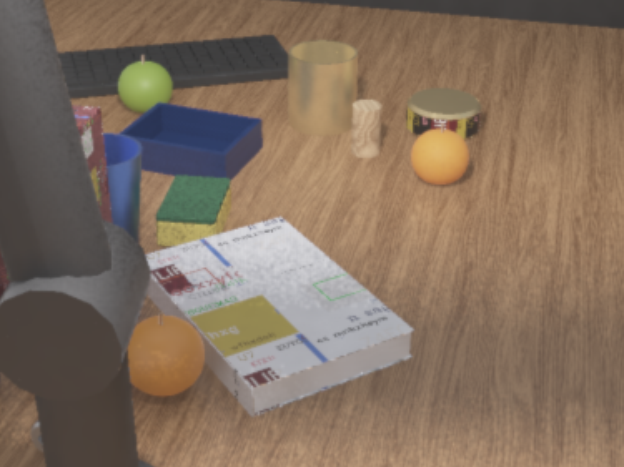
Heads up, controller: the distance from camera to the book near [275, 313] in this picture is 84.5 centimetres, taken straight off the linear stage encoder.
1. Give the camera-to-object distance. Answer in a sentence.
That's 84.5 centimetres.
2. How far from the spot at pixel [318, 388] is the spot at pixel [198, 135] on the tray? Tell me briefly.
Straight line: 46.1 centimetres.
